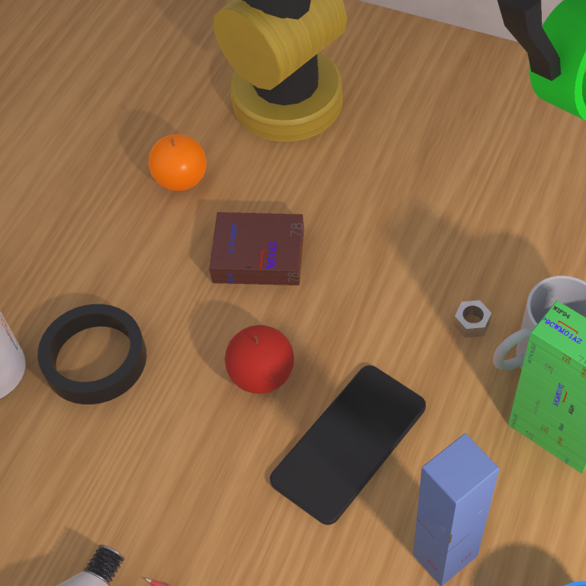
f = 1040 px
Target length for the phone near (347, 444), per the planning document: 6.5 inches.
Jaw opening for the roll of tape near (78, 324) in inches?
roughly 3.8 inches

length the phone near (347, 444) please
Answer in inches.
roughly 6.1 inches

